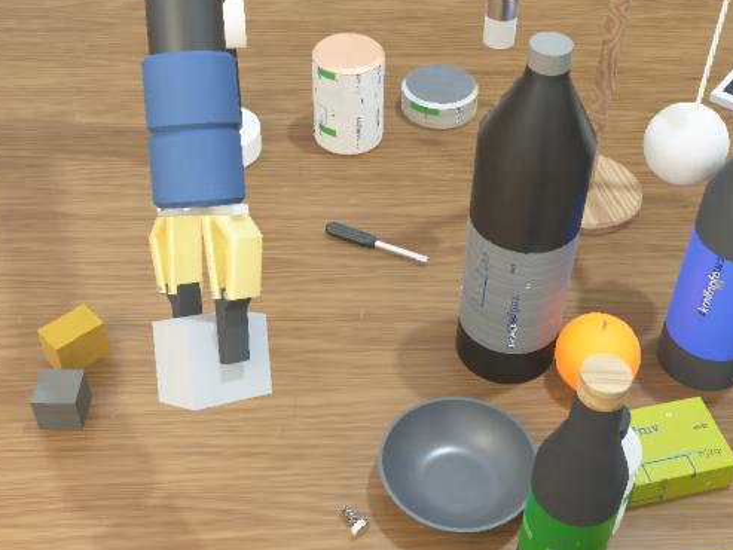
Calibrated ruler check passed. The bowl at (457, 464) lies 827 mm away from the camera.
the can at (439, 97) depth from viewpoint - 1129 mm
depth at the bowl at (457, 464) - 827 mm
